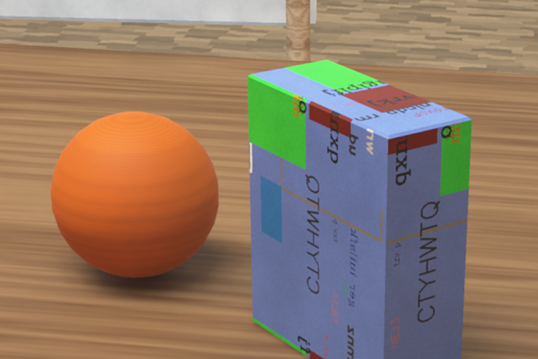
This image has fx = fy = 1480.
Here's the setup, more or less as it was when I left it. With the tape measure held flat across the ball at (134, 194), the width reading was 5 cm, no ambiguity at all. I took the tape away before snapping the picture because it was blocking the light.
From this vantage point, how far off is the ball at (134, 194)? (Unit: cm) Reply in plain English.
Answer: That's 43.5 cm.
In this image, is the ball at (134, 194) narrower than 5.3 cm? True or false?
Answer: True
